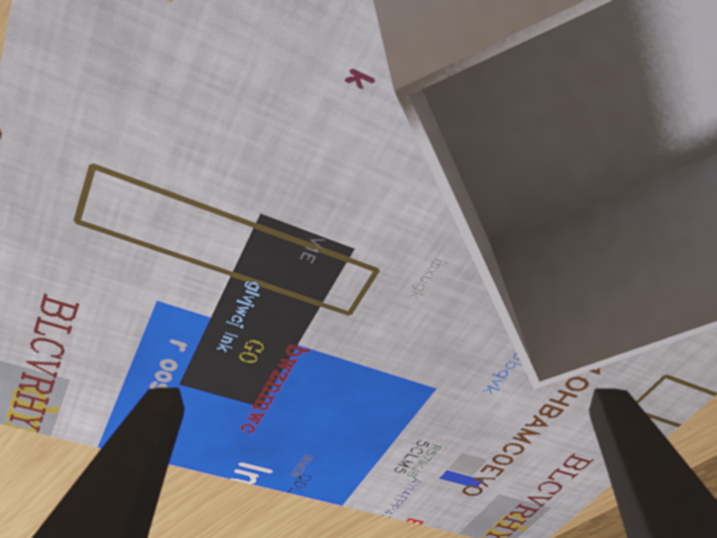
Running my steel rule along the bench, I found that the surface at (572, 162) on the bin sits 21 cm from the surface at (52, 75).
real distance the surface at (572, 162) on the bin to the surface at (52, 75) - 21 cm
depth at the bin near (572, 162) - 28 cm
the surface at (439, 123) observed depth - 26.6 cm
